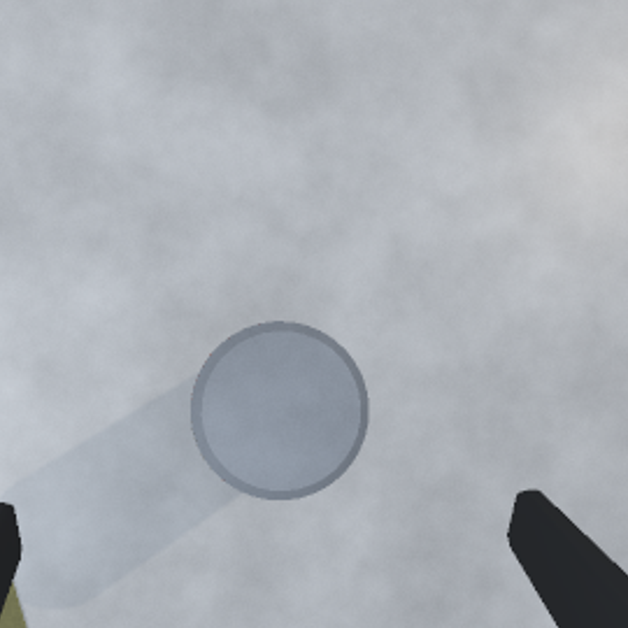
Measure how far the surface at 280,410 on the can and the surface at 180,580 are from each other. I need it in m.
I get 0.158 m.
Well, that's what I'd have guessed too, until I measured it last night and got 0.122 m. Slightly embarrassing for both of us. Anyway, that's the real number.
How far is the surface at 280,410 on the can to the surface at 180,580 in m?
Using the given value, 0.122 m.
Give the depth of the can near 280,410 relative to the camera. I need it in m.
The camera is 0.192 m from the can near 280,410.
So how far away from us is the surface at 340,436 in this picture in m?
0.193 m.
